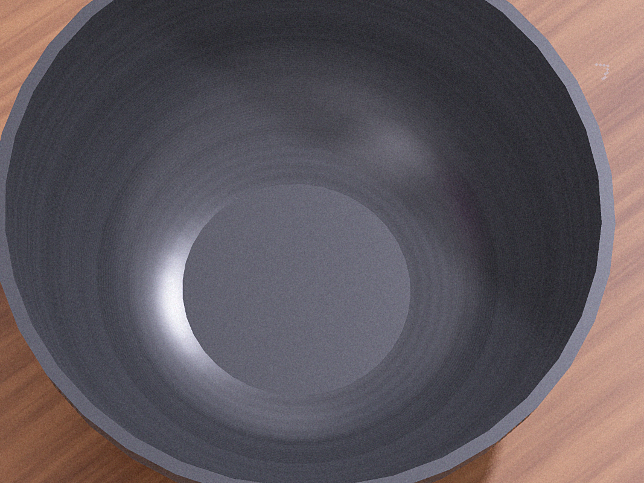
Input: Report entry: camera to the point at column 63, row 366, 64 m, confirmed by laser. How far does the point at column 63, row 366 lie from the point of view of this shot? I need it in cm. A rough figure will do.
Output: 64 m can't be right. It looks like about 64 cm.
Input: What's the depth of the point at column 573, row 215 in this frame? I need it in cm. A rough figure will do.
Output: 66 cm
